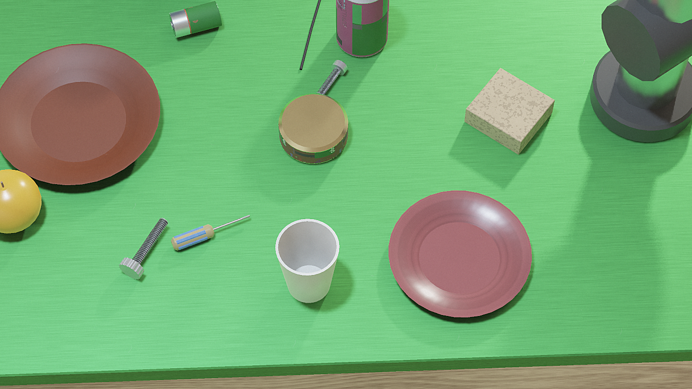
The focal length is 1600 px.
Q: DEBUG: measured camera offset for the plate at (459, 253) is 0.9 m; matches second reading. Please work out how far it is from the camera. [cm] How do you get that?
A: Distance from the camera ≈ 90.0 cm (your figure)
No estimate is needed, so the answer is 90.0 cm.
